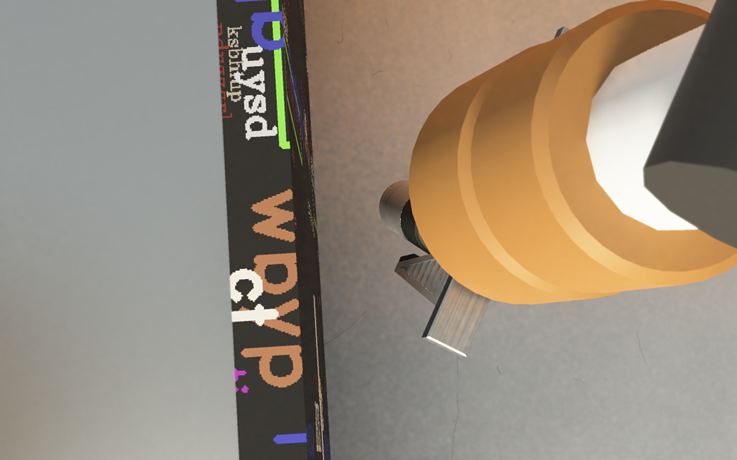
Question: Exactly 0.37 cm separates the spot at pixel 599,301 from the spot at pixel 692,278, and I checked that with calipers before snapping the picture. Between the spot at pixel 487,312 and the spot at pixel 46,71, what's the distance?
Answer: 104.5 cm

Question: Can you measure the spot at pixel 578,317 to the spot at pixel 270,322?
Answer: 29.6 cm

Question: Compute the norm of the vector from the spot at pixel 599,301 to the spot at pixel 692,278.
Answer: About 35.7 cm, going by the photo. Is 0.37 cm a typo?

